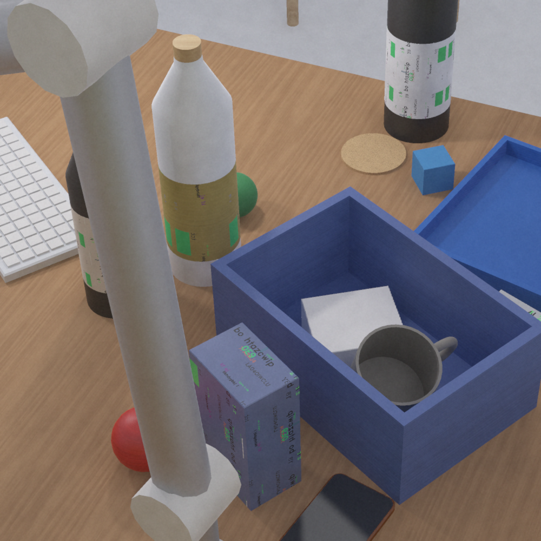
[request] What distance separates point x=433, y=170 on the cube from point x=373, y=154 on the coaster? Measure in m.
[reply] Roughly 0.11 metres in a straight line.
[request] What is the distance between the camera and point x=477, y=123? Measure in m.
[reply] I'd say 1.77 metres.
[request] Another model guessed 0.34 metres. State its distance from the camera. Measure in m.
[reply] Looks like 1.77 metres.
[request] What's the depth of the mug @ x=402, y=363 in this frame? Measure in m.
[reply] 1.39 metres or so.
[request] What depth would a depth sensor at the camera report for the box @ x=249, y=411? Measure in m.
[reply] Its depth is about 1.21 metres.
